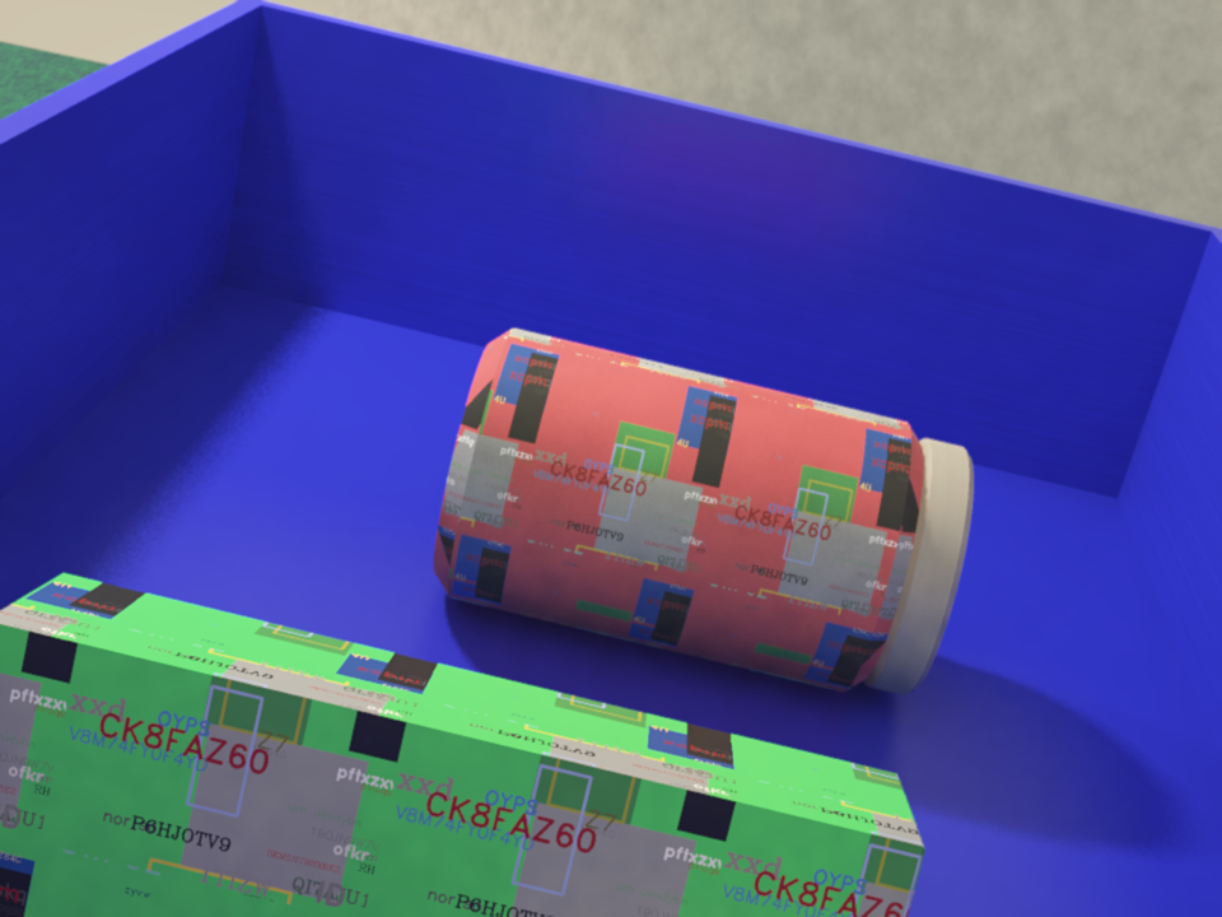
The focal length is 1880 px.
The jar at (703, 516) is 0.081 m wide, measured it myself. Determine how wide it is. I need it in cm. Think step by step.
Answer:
Actual span = 8.1 cm (from the question)
There's nothing to calculate: the width is 8.1 cm.
